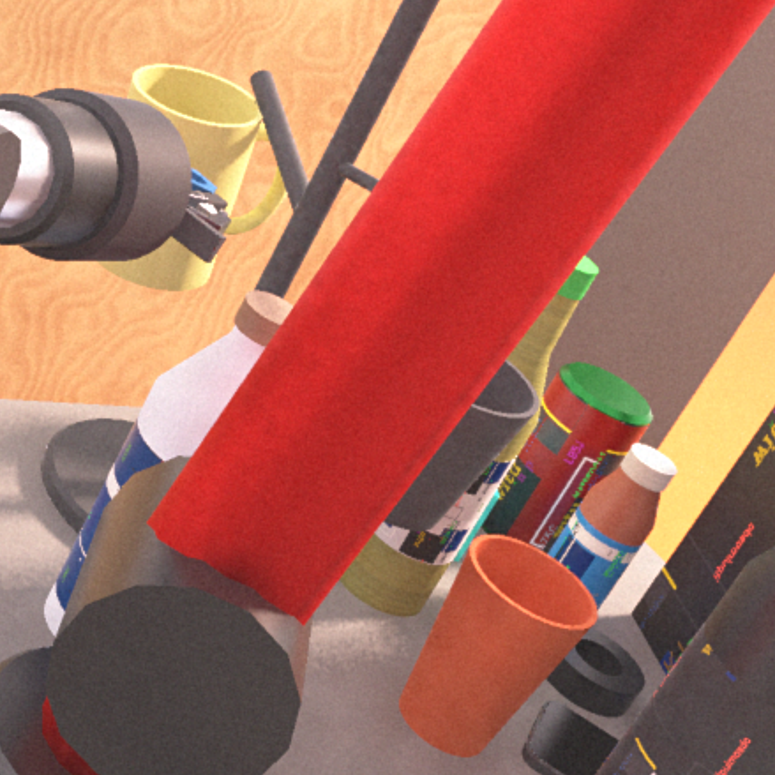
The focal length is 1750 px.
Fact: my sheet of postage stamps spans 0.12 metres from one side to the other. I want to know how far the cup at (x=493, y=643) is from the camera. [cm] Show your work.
Physical size ≈ 6.3 cm
Endpoints: (441, 606), (535, 689)
Size in pixels = √((535 - 441)² + (689 - 606)²) = 125 px
Depth = focal length · physical size / size in pixels = 1750 · 6.3 / 125 = 88.2 cm
